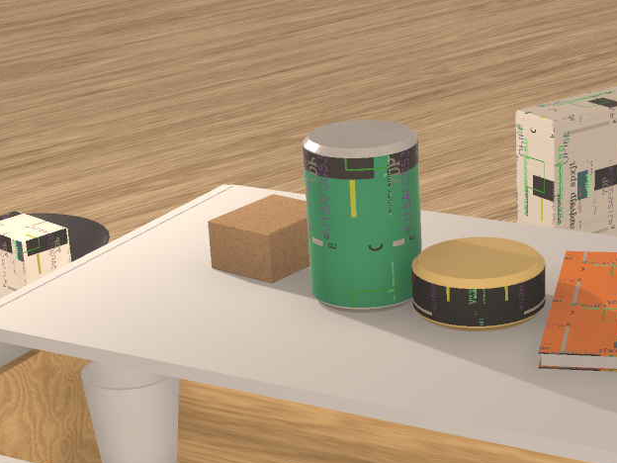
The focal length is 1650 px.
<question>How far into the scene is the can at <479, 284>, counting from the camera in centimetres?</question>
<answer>101.4 cm</answer>
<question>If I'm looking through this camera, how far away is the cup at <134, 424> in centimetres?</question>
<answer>111.5 cm</answer>
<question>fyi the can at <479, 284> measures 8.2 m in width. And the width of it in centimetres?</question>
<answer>It looks closer to 8.2 cm, so I'd double-check that 8.2 m.</answer>
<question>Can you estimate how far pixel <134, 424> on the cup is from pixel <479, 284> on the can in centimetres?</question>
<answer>26.4 cm</answer>
